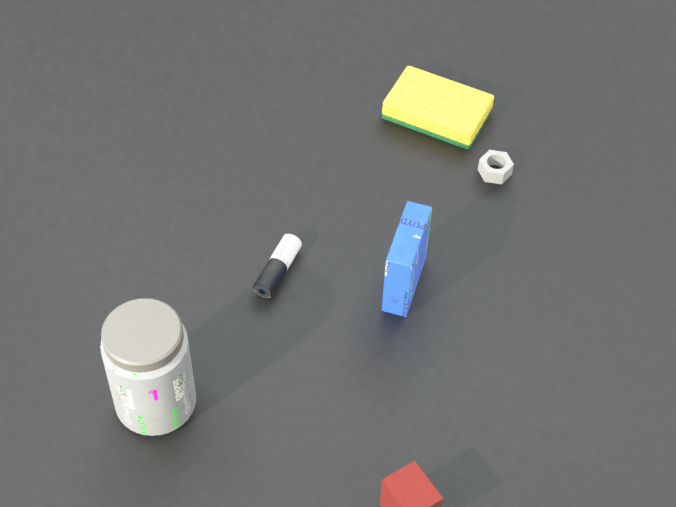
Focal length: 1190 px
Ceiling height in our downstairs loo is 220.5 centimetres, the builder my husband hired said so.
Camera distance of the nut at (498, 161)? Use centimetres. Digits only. 129.4
